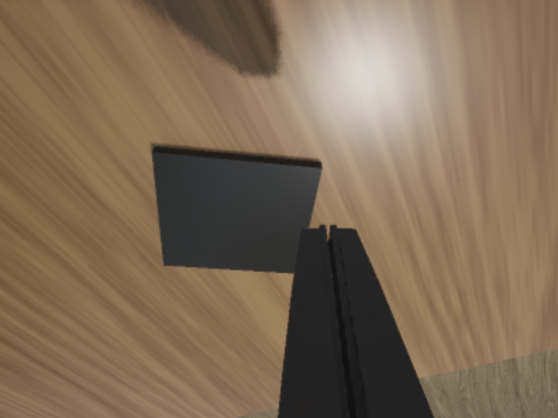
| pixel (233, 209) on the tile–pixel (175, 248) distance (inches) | 1.5 |
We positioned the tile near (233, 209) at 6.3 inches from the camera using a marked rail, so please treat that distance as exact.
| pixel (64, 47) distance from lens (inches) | 4.7 |
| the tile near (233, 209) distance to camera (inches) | 6.3 |
